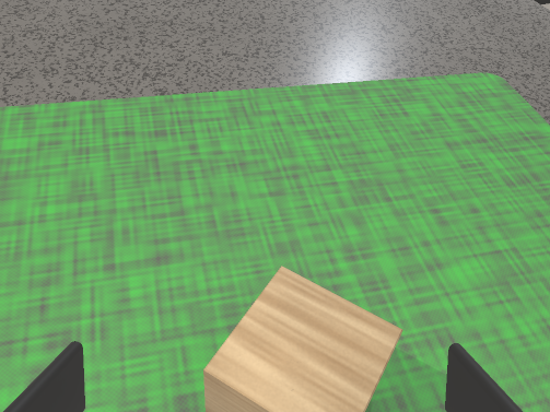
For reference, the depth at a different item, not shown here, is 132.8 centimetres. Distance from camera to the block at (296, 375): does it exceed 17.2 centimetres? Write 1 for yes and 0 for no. 0
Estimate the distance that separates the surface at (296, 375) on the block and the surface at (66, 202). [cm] The segment joining the surface at (296, 375) on the block and the surface at (66, 202) has a length of 13.2 centimetres.
